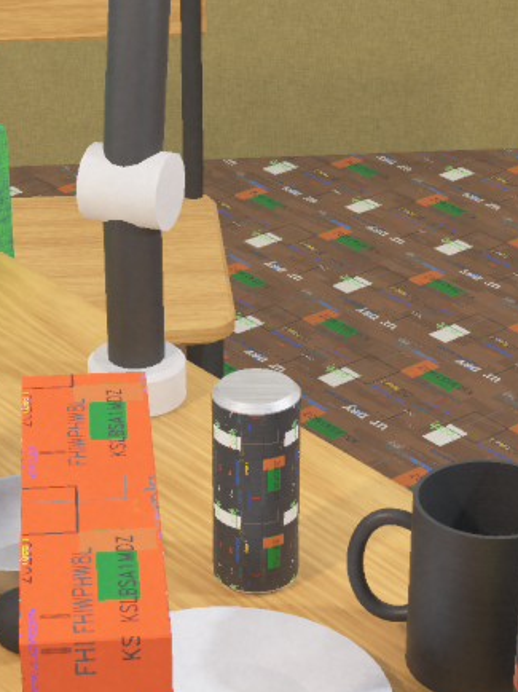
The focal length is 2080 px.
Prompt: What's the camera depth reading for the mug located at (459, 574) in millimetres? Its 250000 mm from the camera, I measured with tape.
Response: It looks closer to 1146 mm, so I'd double-check that 250000 mm.

